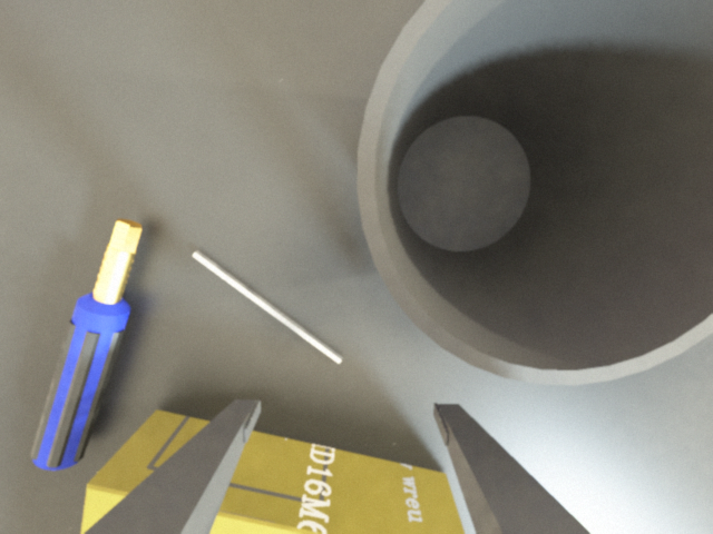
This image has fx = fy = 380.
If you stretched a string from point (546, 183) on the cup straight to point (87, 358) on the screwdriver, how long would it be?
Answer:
~6.8 in
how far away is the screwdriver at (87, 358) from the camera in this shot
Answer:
Around 5.4 in.
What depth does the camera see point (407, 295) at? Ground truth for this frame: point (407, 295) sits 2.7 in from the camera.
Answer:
That's 2.7 in.
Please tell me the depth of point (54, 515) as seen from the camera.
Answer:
6.7 in from the camera.
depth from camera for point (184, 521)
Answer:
It's 2.8 in away.
